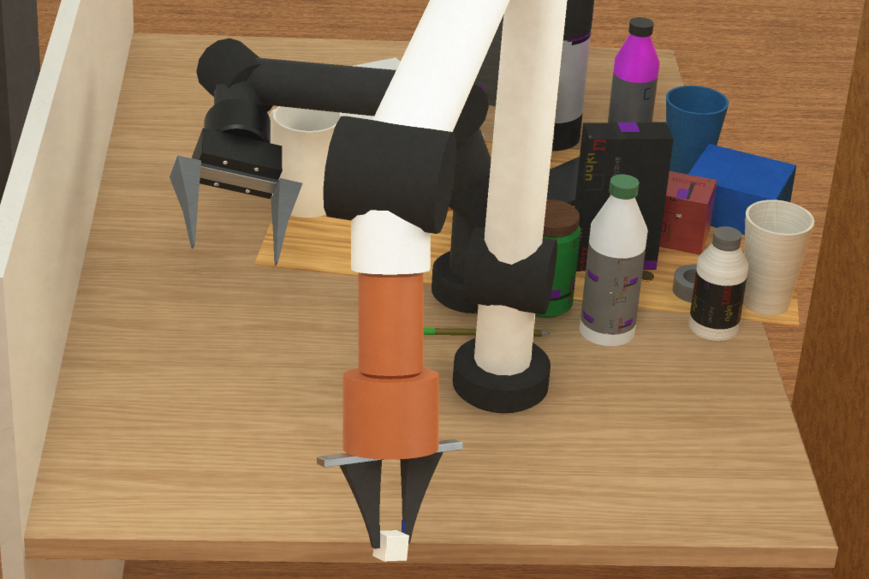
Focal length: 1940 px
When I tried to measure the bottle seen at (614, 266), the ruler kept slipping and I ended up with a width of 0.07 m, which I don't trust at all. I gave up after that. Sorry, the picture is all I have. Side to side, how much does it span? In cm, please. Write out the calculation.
Depth ≈ 204.3 cm
Opposite edges: (588, 257), (643, 263)
Size in pixels = √((643 - 588)² + (263 - 257)²) = 55 px
True size = depth · size in pixels / focal length = 204.3 · 55 / 1940 = 5.8 cm
